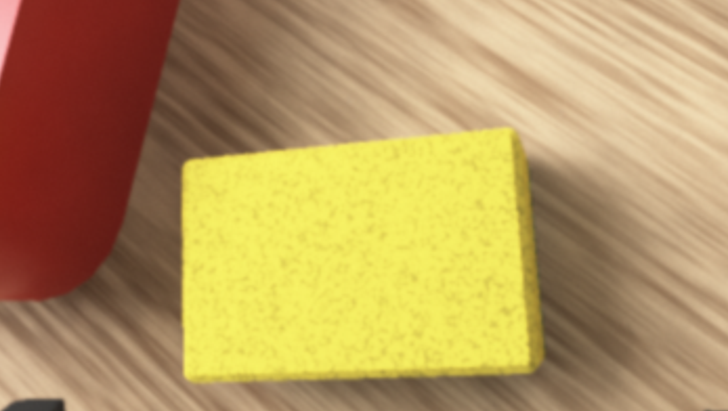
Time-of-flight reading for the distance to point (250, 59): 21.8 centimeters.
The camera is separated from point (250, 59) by 21.8 centimeters.
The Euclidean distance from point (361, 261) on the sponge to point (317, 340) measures 1.8 centimeters.
